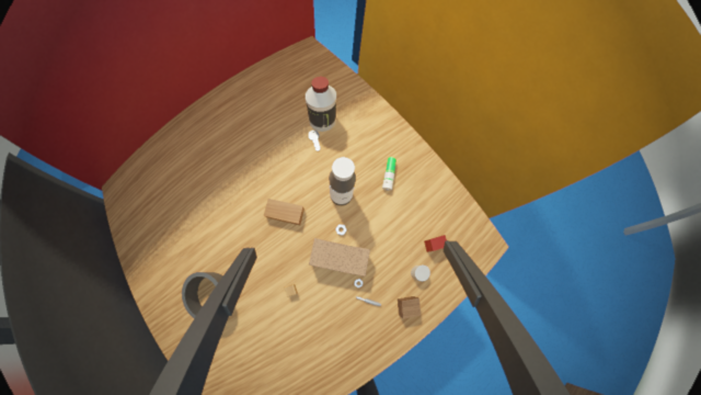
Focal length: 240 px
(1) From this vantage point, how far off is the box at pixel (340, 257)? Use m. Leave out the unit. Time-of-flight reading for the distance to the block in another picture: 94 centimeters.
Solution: 0.382
